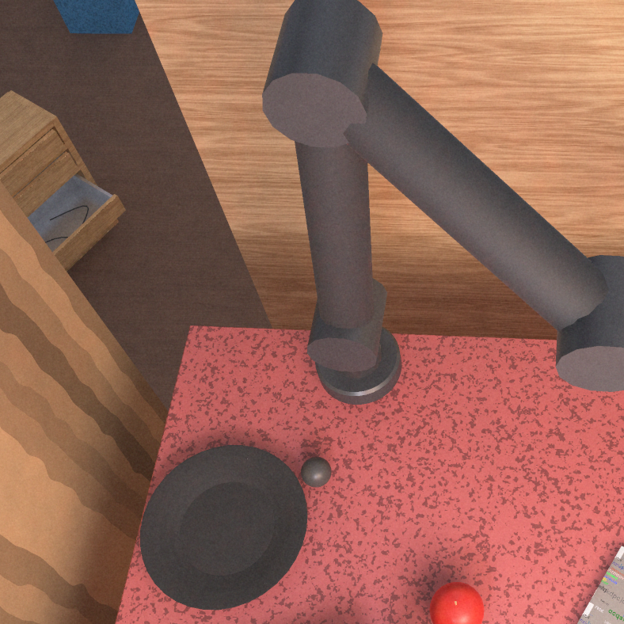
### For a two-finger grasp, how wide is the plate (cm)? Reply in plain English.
About 21.3 centimeters across.

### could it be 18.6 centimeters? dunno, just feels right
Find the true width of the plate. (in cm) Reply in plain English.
Something like 21.3 centimeters.

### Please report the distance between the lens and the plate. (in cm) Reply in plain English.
The plate sits about 116 centimeters away.

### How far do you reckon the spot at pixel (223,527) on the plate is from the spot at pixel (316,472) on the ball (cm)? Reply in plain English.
Roughly 14 centimeters.

